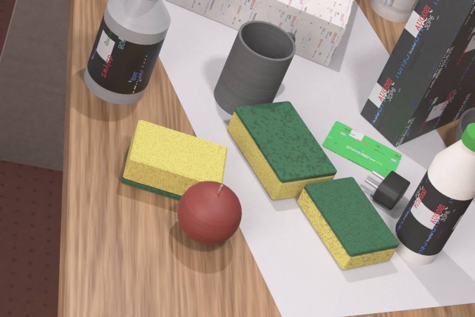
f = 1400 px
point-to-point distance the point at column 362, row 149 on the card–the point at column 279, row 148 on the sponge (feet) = 0.4
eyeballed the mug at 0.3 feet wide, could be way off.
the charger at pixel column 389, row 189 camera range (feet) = 4.9
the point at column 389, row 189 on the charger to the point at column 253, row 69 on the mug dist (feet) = 0.6
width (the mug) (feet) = 0.2
